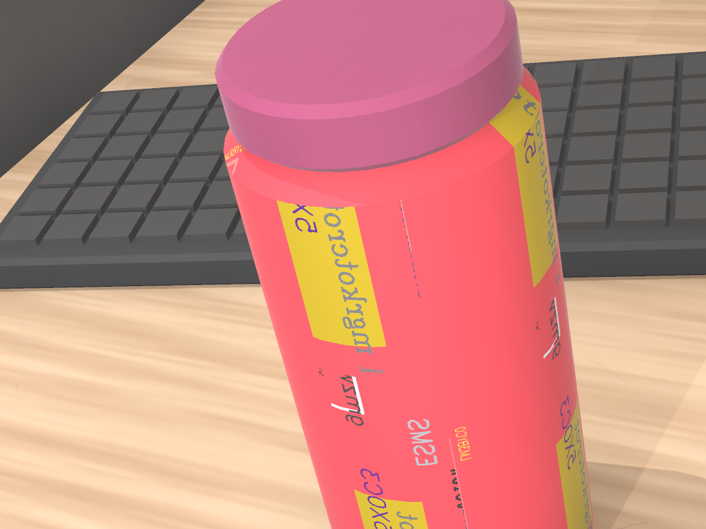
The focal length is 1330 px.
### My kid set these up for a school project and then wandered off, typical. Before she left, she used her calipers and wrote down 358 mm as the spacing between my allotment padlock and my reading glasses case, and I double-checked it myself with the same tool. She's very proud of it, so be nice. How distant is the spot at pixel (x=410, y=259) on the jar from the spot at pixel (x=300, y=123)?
approx. 35 mm

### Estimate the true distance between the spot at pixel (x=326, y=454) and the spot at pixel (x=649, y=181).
approx. 188 mm

